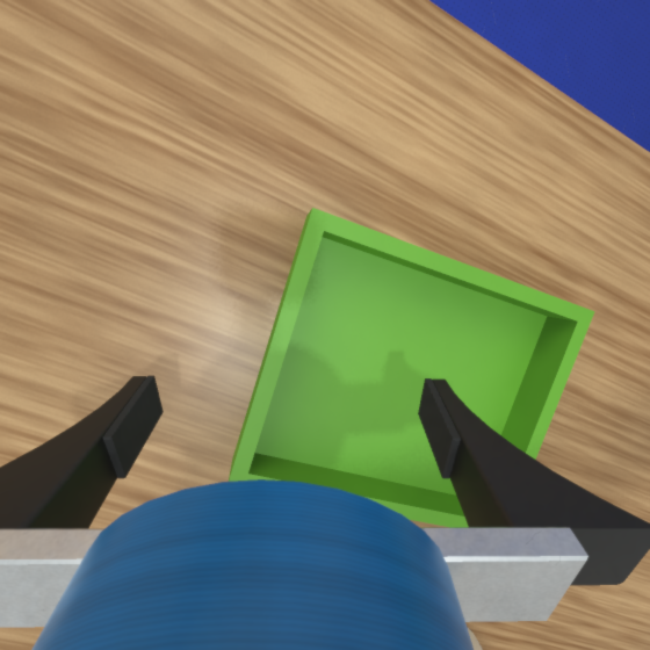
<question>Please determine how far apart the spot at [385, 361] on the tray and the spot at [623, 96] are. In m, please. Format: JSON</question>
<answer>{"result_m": 1.435}</answer>
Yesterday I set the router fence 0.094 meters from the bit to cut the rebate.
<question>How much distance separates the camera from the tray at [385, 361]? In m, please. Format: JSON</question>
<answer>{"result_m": 0.15}</answer>
